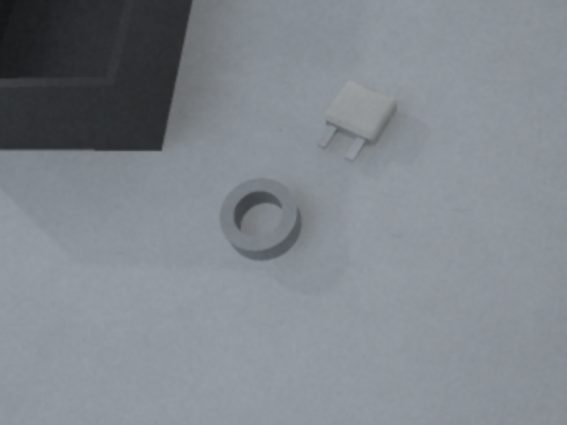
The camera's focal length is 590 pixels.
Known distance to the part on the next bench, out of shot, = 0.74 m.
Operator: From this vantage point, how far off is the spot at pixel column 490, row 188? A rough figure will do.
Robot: ~0.38 m
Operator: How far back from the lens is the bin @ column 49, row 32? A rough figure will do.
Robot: ~0.5 m
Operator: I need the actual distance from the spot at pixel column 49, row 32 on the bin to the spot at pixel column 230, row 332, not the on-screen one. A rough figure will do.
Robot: ~0.3 m
